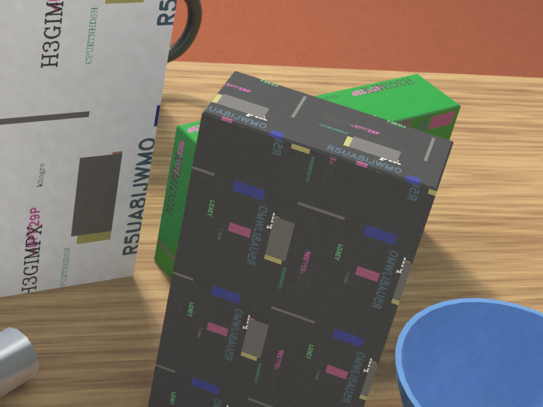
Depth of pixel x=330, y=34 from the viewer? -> 2.439 m
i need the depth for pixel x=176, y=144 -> 0.588 m
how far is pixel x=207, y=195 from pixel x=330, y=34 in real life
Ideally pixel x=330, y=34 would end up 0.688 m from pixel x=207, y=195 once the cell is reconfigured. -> 2.023 m
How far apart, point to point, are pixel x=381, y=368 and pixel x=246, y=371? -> 0.124 m
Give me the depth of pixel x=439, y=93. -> 0.668 m
